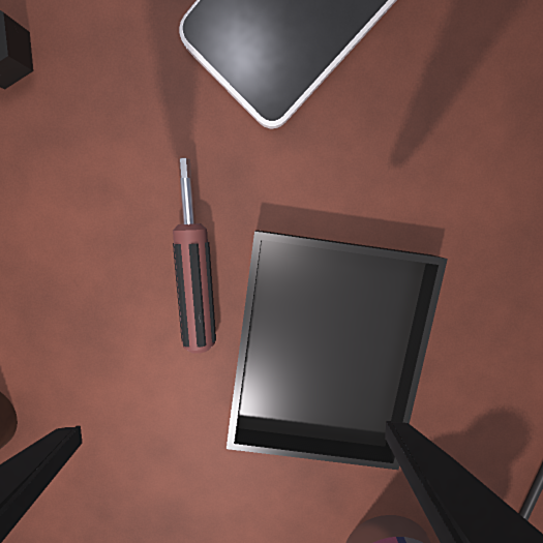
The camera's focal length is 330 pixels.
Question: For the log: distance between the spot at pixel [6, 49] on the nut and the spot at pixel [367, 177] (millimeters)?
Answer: approx. 187 mm

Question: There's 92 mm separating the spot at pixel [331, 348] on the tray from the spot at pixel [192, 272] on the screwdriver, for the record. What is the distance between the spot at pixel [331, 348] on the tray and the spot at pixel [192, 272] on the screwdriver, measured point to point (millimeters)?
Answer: 92 mm

